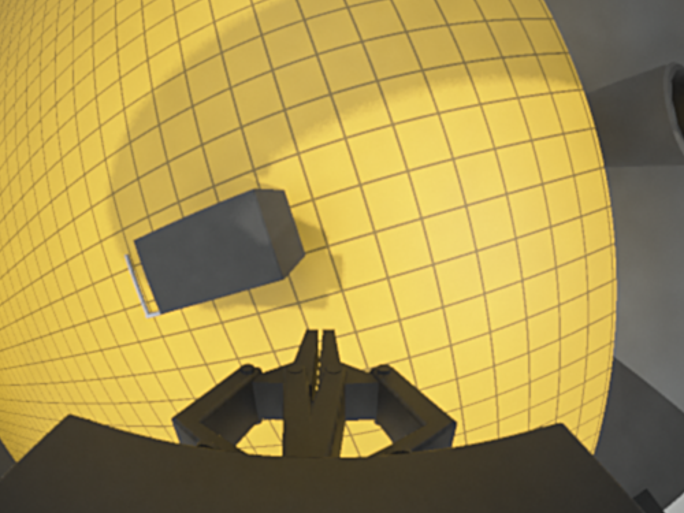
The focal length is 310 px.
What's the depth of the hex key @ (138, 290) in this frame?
18.6 cm.
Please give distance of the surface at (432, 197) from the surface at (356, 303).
7.5 cm.
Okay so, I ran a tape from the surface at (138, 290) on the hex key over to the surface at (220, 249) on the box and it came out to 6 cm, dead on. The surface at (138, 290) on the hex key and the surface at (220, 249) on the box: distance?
6 cm.
